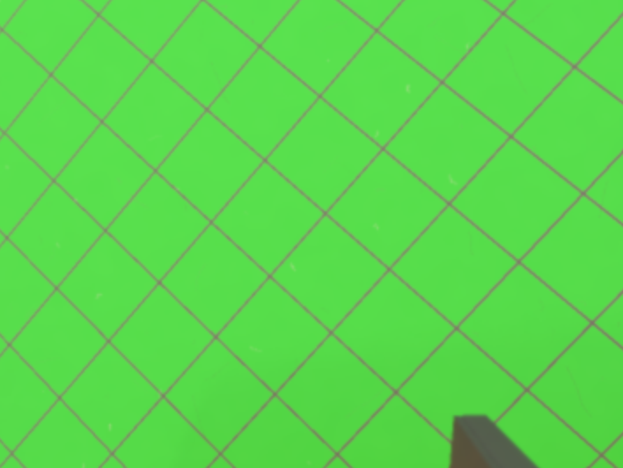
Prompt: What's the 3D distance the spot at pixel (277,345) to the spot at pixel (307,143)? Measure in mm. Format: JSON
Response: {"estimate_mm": 77}

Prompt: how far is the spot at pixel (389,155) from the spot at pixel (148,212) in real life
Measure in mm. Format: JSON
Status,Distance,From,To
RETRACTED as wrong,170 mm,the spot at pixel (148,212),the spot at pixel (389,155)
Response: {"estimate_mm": 96}

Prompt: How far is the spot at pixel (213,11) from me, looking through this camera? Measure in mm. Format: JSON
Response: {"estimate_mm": 255}

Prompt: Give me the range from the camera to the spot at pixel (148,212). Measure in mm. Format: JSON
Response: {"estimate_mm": 249}

